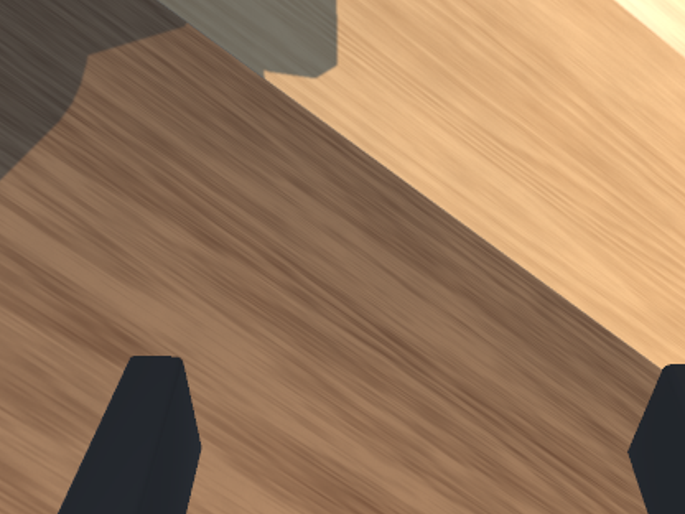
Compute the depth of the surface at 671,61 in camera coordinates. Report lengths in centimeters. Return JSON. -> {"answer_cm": 26.8}
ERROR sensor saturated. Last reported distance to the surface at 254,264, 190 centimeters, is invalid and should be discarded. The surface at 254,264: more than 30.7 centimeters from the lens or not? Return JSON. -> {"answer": true}
